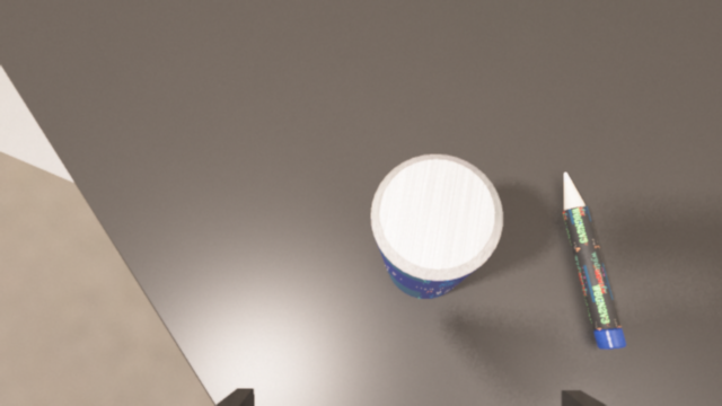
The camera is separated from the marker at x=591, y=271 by 10.7 inches.
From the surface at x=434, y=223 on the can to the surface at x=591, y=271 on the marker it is 6.2 inches.
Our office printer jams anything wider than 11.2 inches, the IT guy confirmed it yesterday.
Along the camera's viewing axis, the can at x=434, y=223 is 6.7 inches out.
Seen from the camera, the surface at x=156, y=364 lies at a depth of 28.4 inches.
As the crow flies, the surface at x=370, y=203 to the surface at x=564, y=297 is 5.7 inches.
